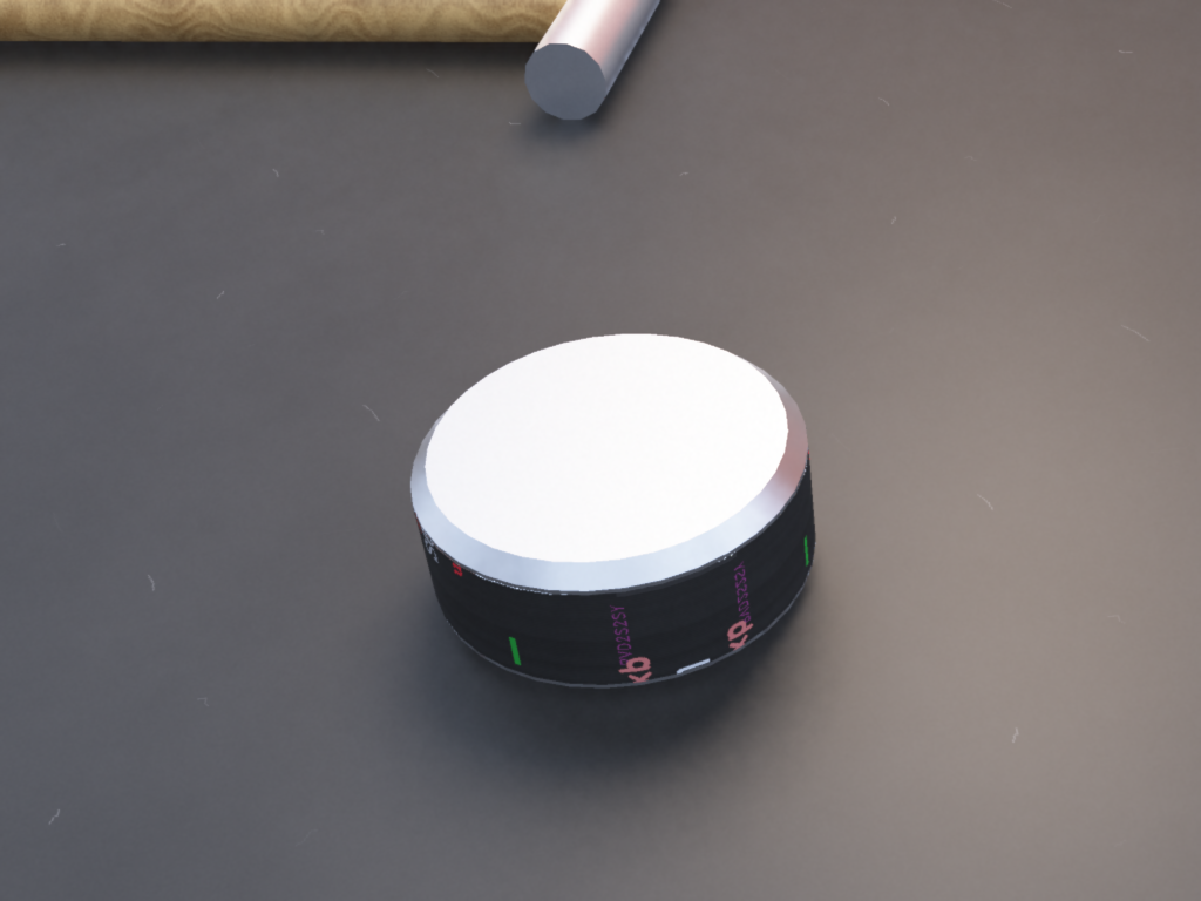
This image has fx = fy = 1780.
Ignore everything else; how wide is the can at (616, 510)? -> 8.1 centimeters
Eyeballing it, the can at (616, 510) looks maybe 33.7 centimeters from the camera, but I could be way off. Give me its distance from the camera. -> 35.8 centimeters
